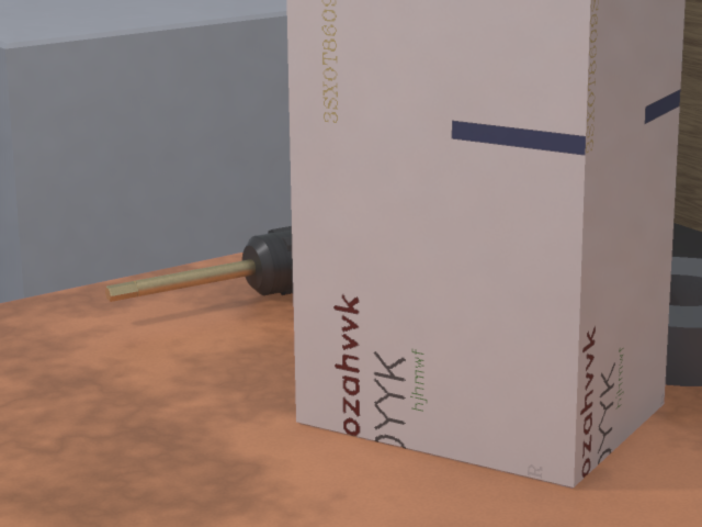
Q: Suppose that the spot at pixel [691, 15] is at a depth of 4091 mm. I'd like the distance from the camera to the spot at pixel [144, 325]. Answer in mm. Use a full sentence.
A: Along the camera's viewing axis, the spot at pixel [144, 325] is 604 mm out.
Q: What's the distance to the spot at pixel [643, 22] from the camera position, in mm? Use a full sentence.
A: Relative to the camera, the spot at pixel [643, 22] sits at a depth of 458 mm.
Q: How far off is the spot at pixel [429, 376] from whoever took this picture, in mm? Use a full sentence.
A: The z-distance from the camera to the spot at pixel [429, 376] is 481 mm.
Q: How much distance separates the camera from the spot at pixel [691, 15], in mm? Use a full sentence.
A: The spot at pixel [691, 15] has a depth from the camera of 4091 mm.
